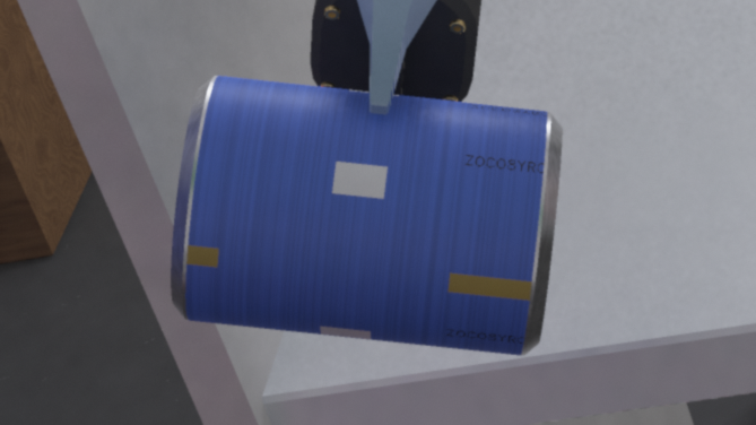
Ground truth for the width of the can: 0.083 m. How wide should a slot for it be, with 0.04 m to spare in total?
0.123 m
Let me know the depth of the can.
Approx. 0.99 m
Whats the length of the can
Approx. 0.136 m
